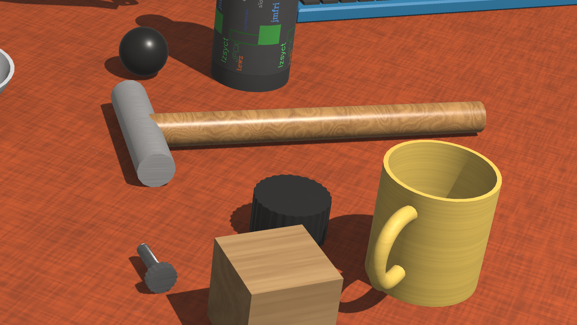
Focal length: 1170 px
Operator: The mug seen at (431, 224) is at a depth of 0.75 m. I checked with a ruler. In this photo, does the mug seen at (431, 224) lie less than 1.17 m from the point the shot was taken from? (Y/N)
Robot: Y
